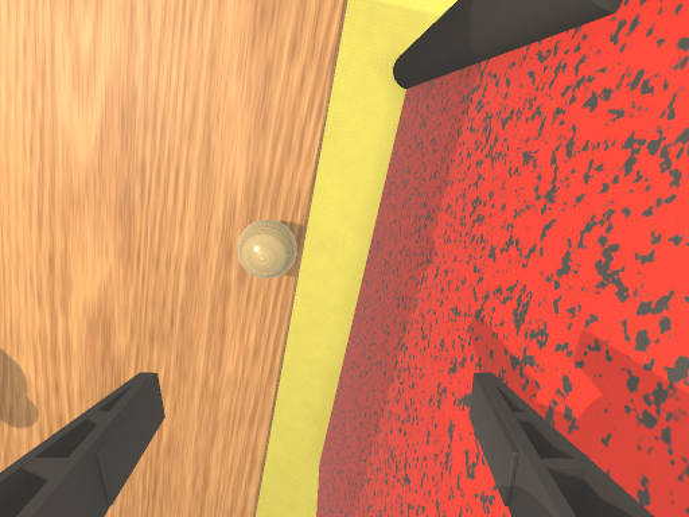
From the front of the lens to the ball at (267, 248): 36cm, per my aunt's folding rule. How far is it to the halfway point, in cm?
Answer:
18 cm
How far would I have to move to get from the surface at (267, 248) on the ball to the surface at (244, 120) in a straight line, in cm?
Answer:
11.8 cm
